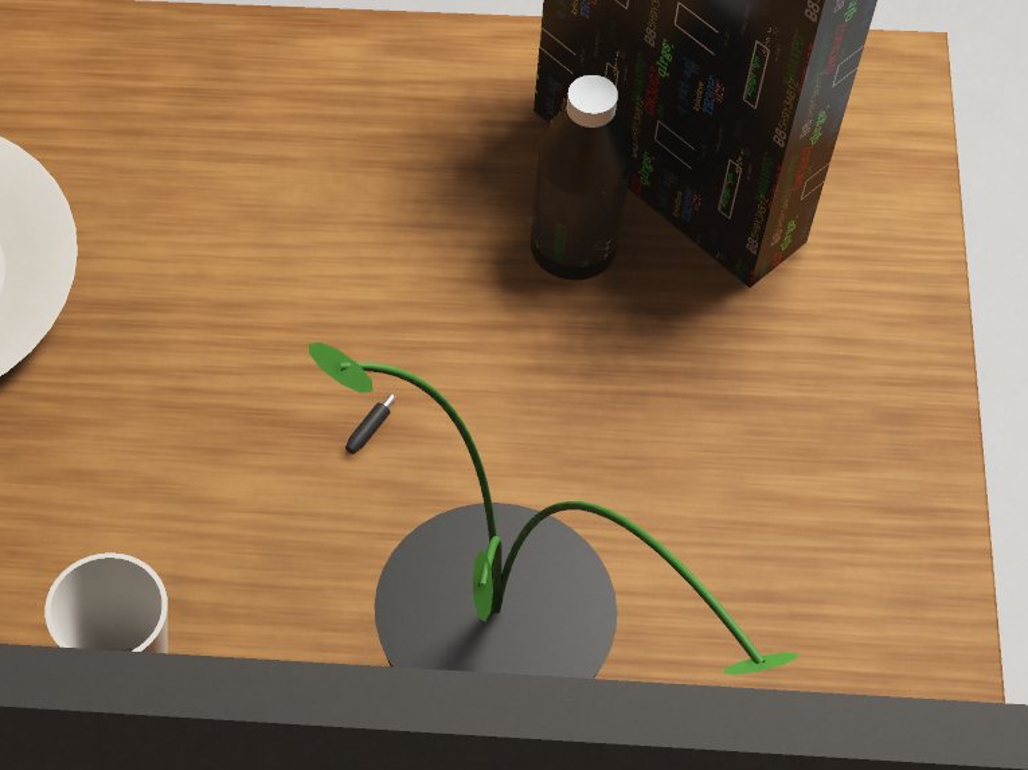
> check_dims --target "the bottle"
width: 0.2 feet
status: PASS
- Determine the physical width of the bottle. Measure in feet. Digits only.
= 0.2
